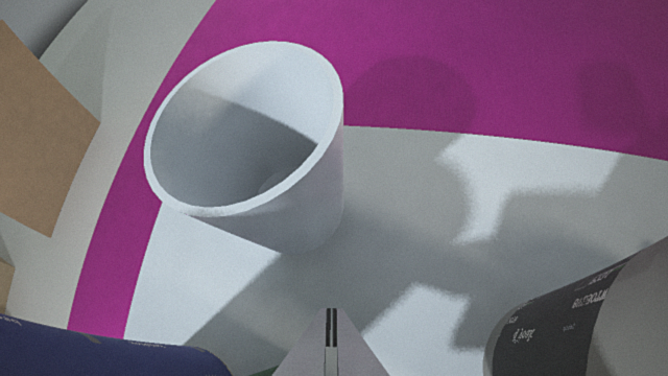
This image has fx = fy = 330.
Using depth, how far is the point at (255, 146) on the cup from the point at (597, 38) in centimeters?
approx. 29.2 cm
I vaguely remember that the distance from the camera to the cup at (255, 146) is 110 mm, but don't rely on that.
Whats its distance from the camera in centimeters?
approx. 16.1 cm
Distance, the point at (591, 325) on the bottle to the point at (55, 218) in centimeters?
approx. 218.7 cm
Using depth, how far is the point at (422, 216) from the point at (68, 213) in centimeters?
approx. 203.6 cm
